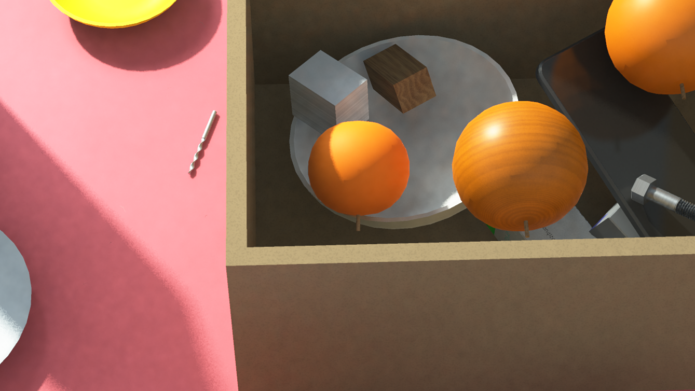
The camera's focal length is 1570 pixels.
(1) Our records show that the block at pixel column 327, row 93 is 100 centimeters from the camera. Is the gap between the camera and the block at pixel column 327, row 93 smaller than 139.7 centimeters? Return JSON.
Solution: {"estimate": true}
